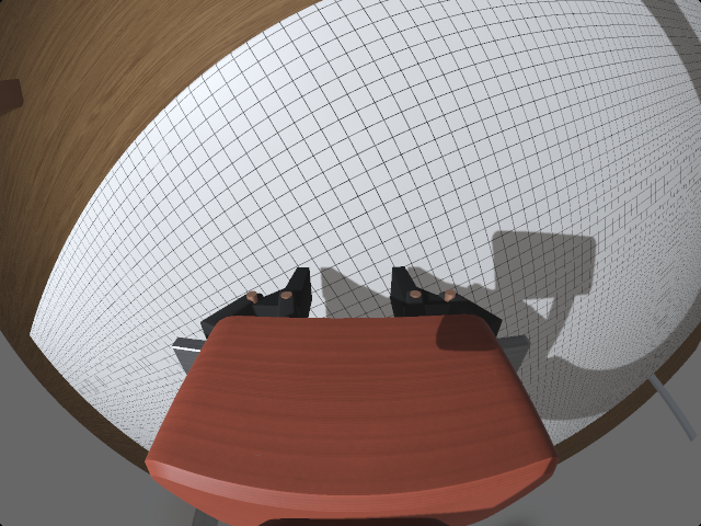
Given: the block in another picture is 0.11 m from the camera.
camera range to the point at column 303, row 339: 0.061 m
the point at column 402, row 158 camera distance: 0.124 m
